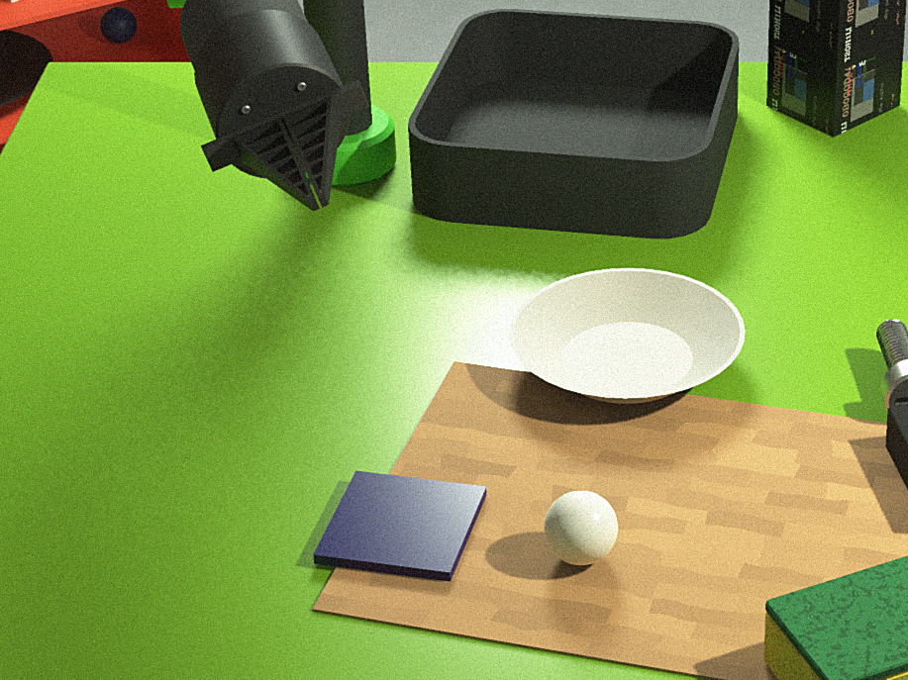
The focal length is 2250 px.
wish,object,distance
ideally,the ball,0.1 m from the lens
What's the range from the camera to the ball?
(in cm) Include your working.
Actual size ≈ 4.0 cm
Endpoints: (544, 528), (617, 528)
Size in pixels = 617 − 544 = 73 px
Distance from the camera = focal length × actual size / size in pixels = 2250 × 4.0 / 73 = 123.3 cm
